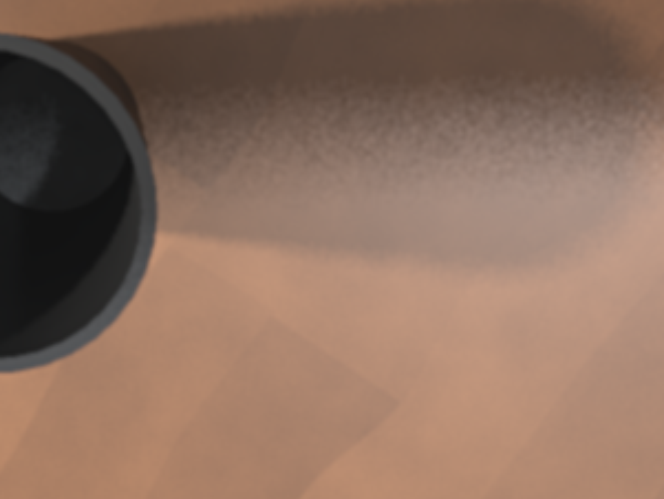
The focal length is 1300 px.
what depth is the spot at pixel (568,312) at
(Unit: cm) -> 34.6 centimetres
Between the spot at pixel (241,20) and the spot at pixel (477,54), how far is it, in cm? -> 5.9 centimetres
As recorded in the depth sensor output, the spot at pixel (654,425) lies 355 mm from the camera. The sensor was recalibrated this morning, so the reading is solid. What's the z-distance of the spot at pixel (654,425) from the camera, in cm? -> 35.5 centimetres
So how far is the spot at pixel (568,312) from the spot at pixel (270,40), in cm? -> 10.4 centimetres
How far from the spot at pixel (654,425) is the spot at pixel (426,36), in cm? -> 12 centimetres
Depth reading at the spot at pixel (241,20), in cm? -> 32.2 centimetres
